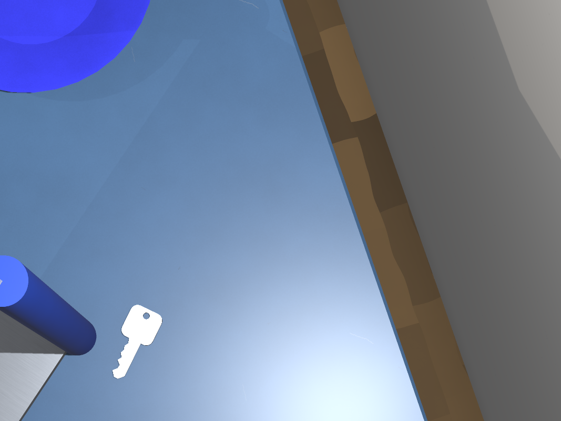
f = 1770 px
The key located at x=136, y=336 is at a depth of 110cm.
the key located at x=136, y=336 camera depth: 110cm
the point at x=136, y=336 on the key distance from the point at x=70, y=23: 21cm
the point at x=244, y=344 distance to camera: 110cm
